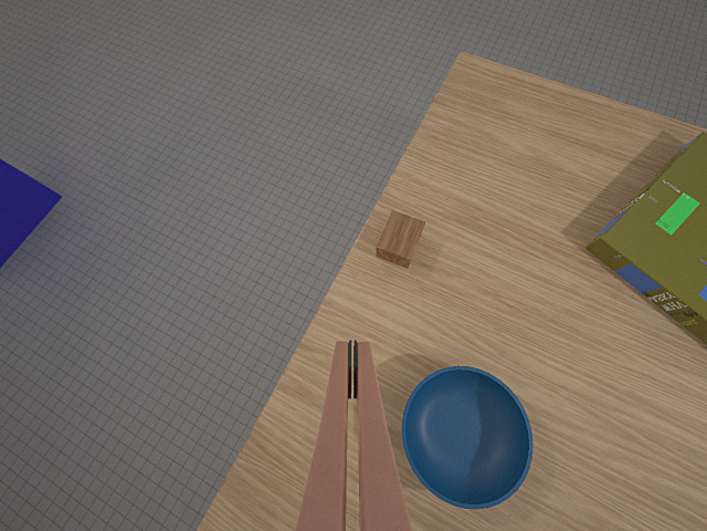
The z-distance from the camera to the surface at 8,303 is 103.2 centimetres.
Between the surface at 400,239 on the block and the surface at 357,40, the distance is 132.5 centimetres.
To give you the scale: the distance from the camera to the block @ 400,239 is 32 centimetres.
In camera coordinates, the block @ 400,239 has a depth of 32 centimetres.
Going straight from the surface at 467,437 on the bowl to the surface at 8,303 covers 137.7 centimetres.
